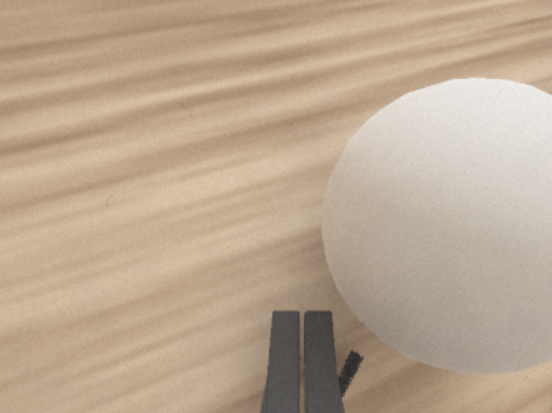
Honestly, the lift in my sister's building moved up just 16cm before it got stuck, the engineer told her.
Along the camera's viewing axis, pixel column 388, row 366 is 11.9cm out.
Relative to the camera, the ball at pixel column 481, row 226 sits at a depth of 6.8cm.
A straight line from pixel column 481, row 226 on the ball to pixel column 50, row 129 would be 9.4cm long.
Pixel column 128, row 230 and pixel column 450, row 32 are 11.5cm apart.
